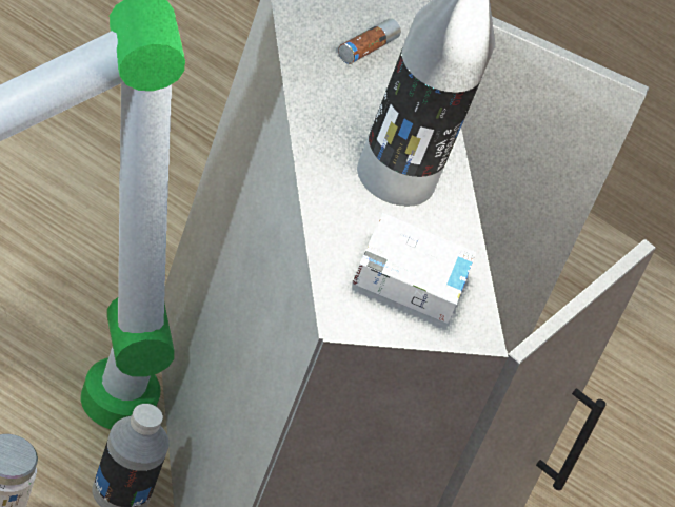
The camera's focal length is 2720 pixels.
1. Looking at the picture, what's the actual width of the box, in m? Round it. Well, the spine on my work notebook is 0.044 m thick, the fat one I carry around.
It measures about 0.1 m.
